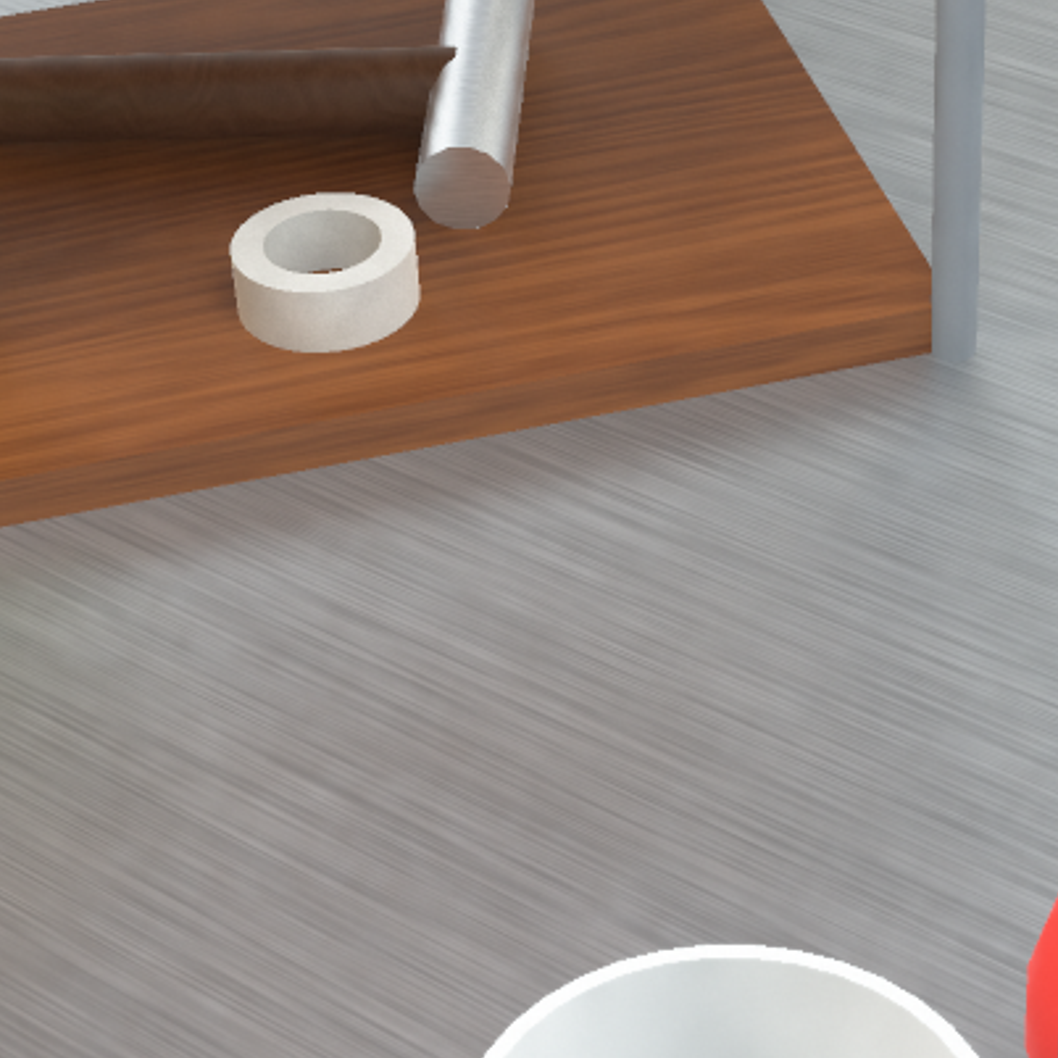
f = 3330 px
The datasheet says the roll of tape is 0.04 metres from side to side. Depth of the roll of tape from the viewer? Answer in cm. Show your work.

Physical size ≈ 4.0 cm, as given
Endpoints: (234, 284), (414, 261)
Size in pixels = √((414 - 234)² + (284 - 261)²) = 181 px
Depth = focal length · physical size / size in pixels = 3330 · 4.0 / 181 = 73.6 cm
